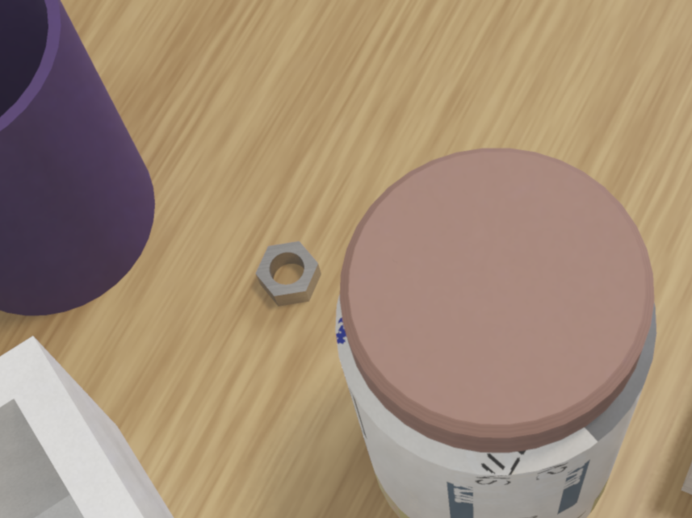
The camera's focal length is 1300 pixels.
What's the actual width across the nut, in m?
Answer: 0.018
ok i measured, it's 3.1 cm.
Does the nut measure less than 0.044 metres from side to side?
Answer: Yes.
